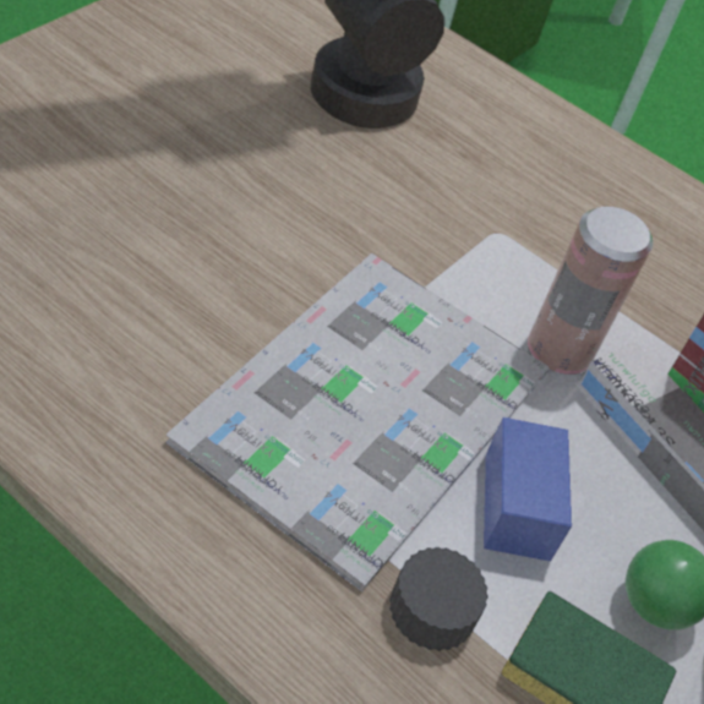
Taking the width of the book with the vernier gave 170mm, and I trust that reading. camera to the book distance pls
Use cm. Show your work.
Actual span = 17.0 cm (your figure)
Opposite edges: (276, 336), (452, 485)
Apparent span = √((452 − 276)² + (485 − 336)²) = 231 px
Focal length ≈ 1160 px
Depth = focal length × actual span ÷ apparent span = 1160 × 17.0 ÷ 231 = 85.4 cm
